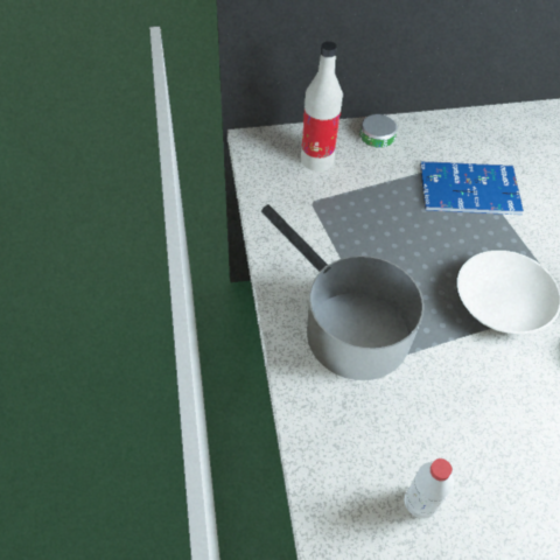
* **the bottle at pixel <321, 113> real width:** 0.07 meters
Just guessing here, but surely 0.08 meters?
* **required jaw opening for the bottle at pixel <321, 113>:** 0.07 meters
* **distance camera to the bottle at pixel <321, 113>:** 1.4 meters
